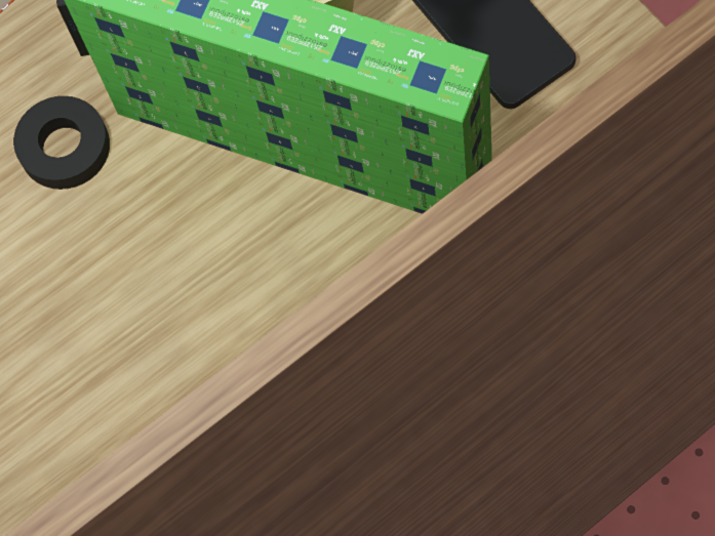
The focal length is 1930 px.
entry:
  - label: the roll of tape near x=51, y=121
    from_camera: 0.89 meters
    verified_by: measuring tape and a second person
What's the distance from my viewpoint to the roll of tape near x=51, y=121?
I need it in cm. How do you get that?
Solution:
Distance ≈ 89.0 cm (given)
Answer: 89.0 cm
